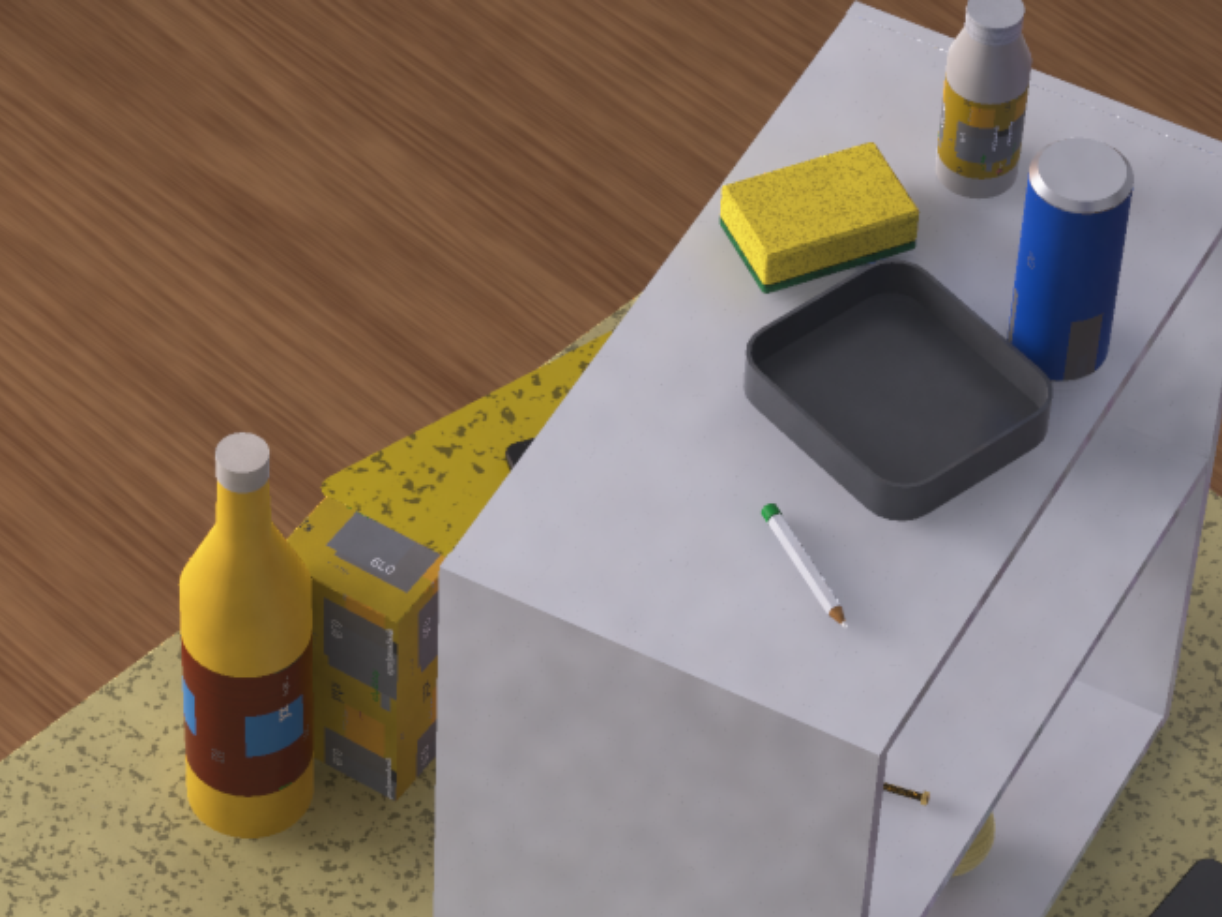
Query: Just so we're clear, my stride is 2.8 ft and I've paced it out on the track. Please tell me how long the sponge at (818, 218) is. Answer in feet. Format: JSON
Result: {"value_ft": 0.3}
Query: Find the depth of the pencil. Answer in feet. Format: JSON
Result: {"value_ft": 9.4}
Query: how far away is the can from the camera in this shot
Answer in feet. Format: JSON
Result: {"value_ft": 9.4}
